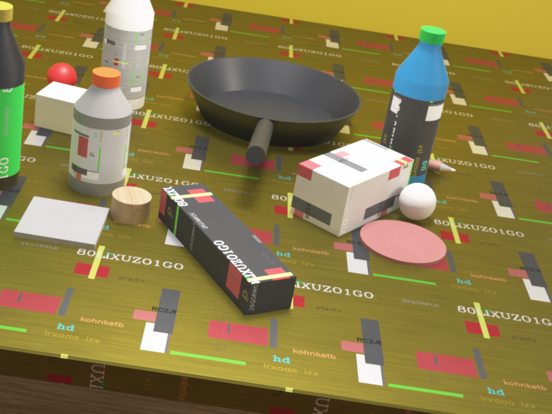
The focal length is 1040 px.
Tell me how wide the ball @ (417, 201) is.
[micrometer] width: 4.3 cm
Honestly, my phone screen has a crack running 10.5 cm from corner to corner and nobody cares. 4.3 cm
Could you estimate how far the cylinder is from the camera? ~112.2 cm
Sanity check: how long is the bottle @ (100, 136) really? ~14.6 cm
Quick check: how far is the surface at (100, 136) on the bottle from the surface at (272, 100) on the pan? ~43.8 cm
